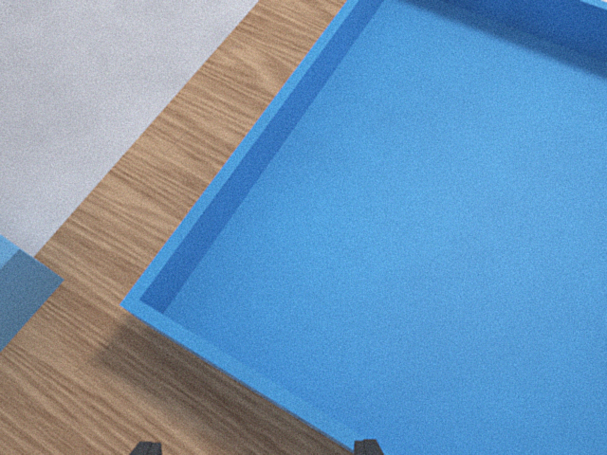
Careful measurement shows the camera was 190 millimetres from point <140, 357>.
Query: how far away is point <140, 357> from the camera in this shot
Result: 190 millimetres.
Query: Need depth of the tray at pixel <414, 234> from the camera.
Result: 207 millimetres.
